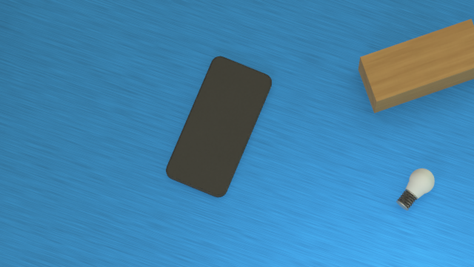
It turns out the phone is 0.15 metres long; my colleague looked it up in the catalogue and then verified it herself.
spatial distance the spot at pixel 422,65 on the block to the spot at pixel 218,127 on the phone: 0.24 metres
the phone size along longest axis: 0.15 metres
